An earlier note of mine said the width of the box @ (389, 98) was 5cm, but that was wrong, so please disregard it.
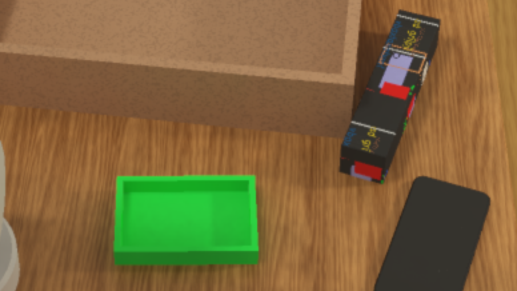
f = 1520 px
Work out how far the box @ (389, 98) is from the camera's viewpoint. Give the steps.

Real span ≈ 4.9 cm
Edges: (367, 86), (414, 105)
Apparent span = √((414 - 367)² + (105 - 86)²) = 51 px
Depth = focal length × real span / apparent span = 1520 × 4.9 / 51 = 146.0 cm
